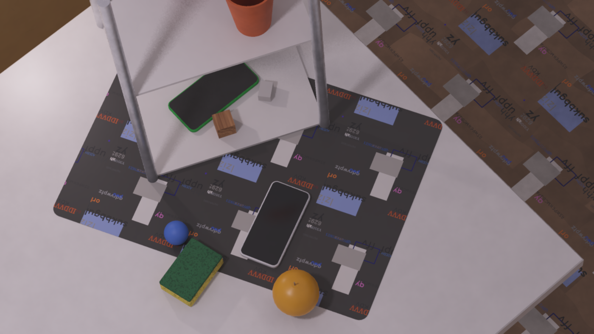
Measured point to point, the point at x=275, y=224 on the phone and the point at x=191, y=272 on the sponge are 0.16 meters apart.
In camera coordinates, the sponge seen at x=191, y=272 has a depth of 3.2 meters.
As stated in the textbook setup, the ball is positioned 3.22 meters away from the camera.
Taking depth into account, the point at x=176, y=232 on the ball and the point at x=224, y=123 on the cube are 0.21 meters apart.
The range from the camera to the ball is 3.22 meters.
